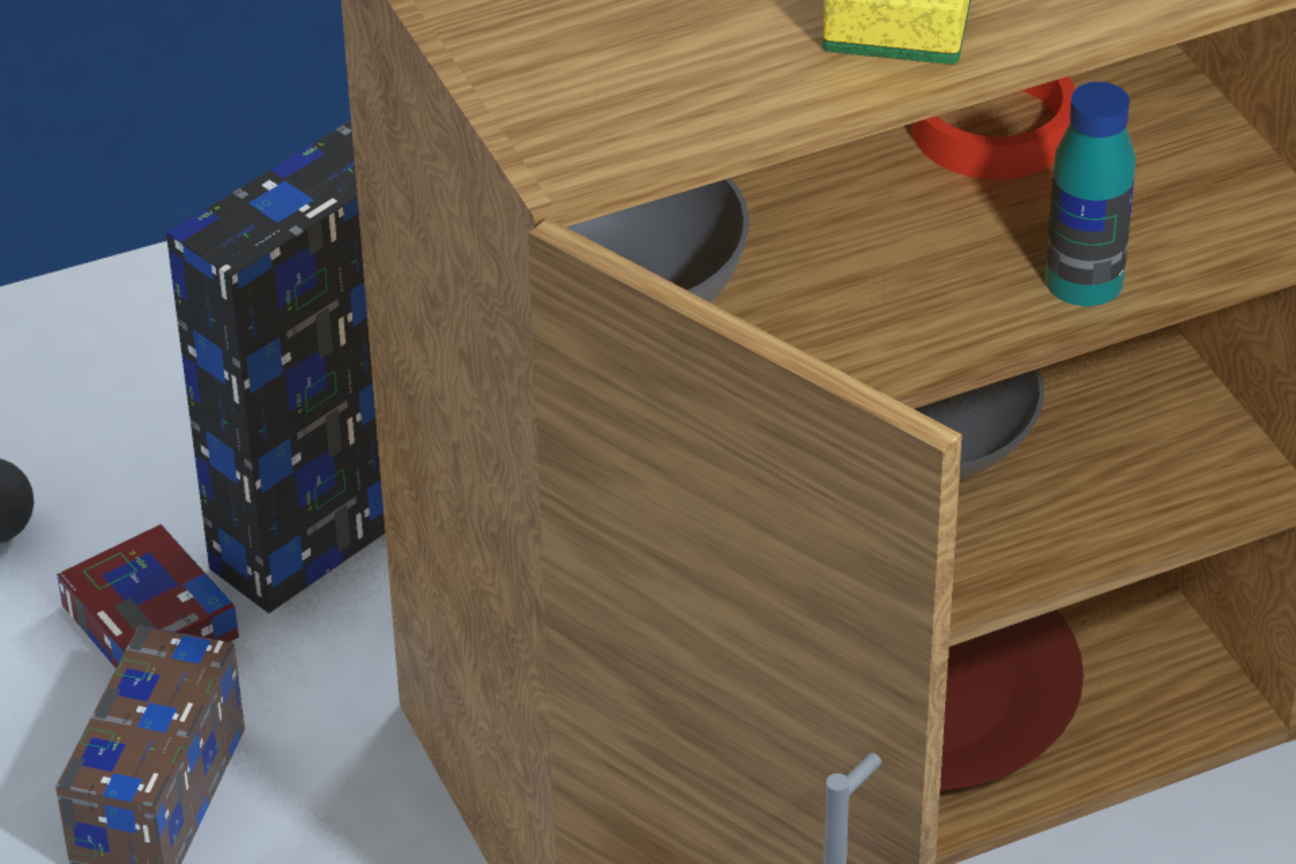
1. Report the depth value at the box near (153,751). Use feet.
Roughly 7.3 ft.
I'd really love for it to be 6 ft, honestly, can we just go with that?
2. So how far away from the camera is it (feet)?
Roughly 7.3 ft.
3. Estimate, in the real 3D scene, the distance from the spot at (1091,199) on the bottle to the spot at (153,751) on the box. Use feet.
Roughly 2.2 ft.
